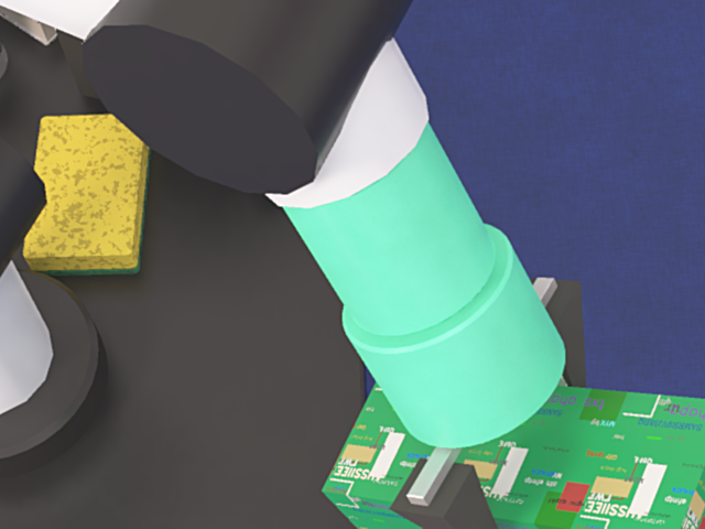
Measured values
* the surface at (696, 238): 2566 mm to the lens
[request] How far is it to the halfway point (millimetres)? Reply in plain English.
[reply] Going by the figure you gave, it's 1283 mm.
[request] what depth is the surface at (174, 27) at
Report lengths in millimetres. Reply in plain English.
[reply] It's 831 mm away.
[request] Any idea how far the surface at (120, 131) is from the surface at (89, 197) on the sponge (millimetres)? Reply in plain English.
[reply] 71 mm
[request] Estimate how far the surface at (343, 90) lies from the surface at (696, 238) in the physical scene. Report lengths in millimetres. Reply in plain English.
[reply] Straight line: 1768 mm.
